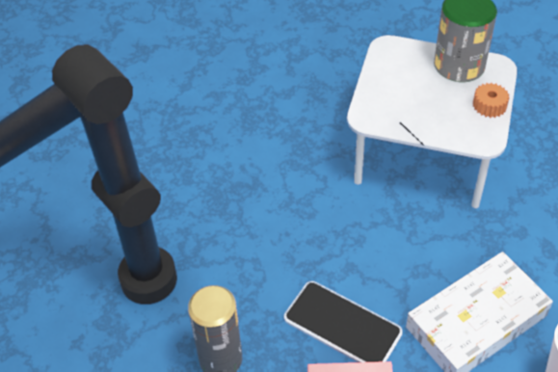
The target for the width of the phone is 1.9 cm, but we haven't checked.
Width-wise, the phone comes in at 6.7 cm.
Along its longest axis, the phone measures 14 cm.
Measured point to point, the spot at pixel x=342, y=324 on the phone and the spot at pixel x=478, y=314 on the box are 17 cm apart.
